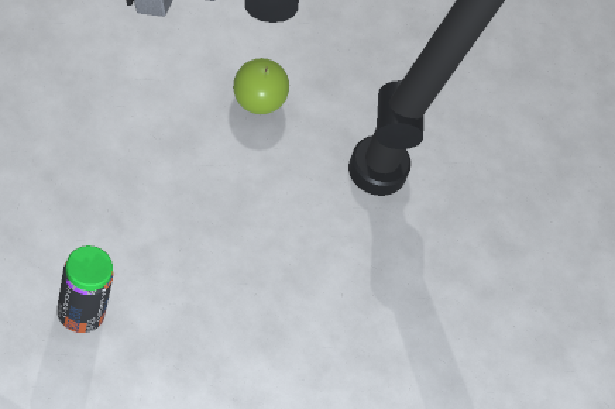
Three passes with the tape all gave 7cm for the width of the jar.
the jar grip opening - 7cm.
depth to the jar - 268cm.
